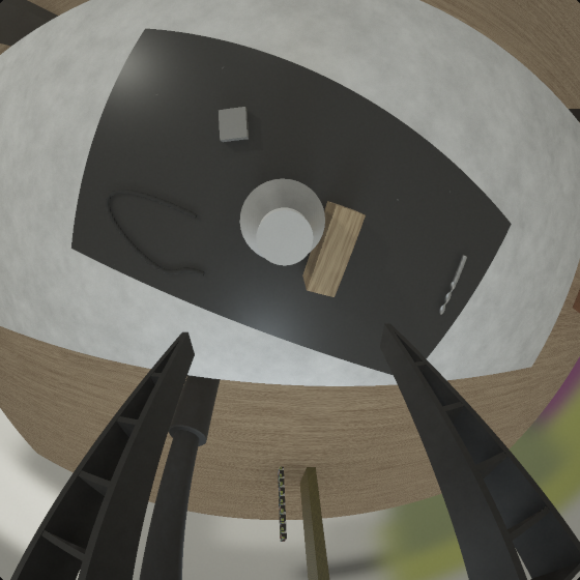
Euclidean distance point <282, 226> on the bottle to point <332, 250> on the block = 0.156 m
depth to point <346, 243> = 0.273 m
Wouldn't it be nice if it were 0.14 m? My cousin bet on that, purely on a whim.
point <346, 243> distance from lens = 0.273 m
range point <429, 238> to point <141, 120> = 0.426 m
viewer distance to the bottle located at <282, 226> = 0.128 m
